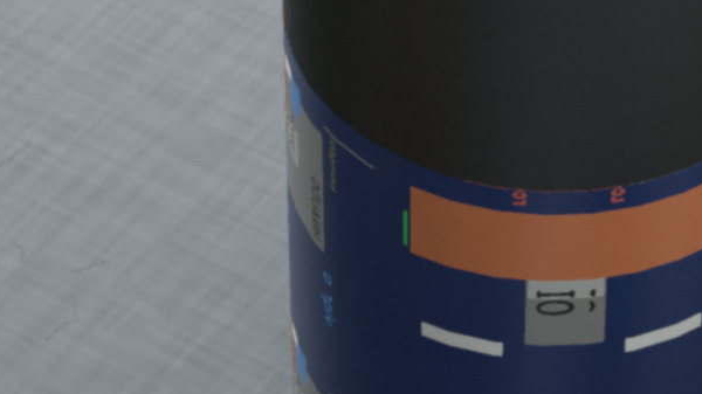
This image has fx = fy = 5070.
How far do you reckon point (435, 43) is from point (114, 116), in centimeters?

24.6

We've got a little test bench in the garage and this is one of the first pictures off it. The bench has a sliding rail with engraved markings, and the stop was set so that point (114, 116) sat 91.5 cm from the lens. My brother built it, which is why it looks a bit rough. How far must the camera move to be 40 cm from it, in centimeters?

51.5

